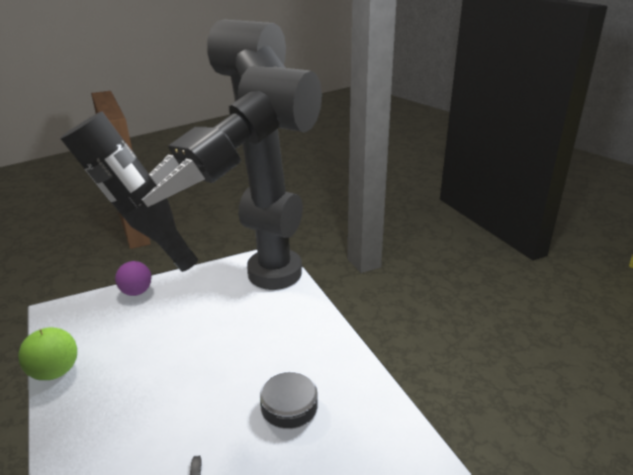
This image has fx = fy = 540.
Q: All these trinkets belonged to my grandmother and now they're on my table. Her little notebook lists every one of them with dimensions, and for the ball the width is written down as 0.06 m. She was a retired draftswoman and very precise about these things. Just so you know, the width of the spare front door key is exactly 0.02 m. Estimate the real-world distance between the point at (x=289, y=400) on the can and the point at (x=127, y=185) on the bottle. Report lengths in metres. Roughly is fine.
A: 0.36 m
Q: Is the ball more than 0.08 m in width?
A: nope
